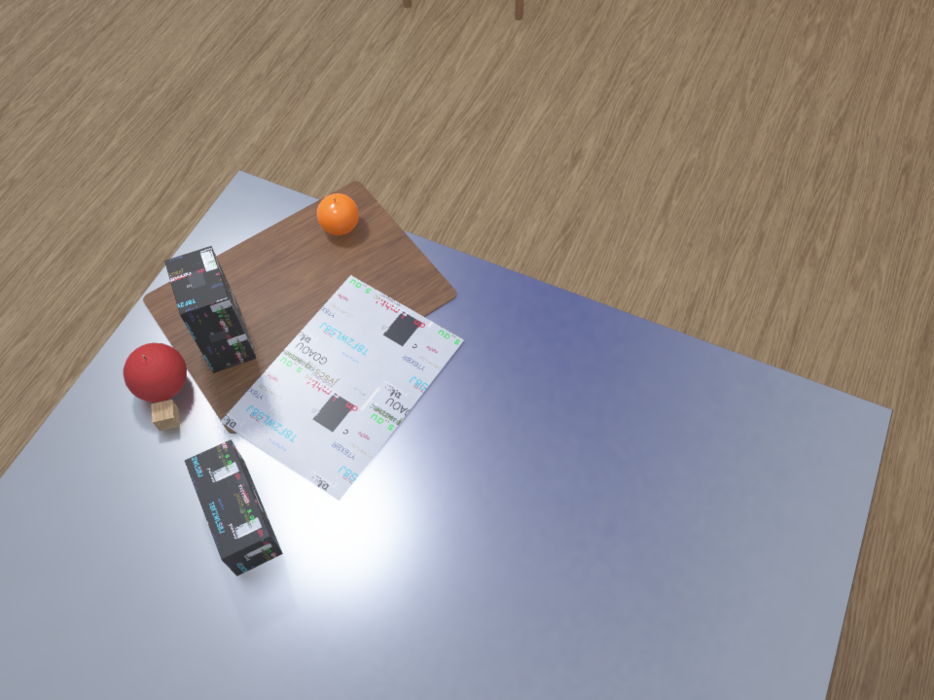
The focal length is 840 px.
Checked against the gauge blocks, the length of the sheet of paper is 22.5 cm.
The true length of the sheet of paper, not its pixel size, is 22.5 cm.
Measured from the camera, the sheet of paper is 91.5 cm away.
